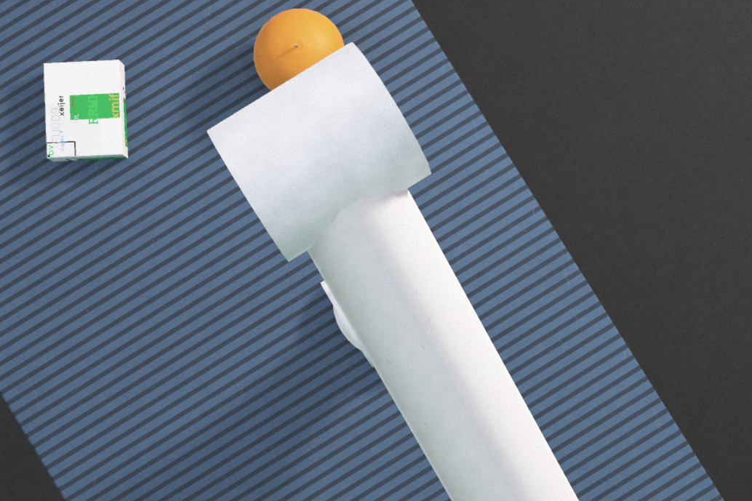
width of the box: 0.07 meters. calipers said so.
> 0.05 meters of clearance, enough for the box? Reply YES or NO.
NO
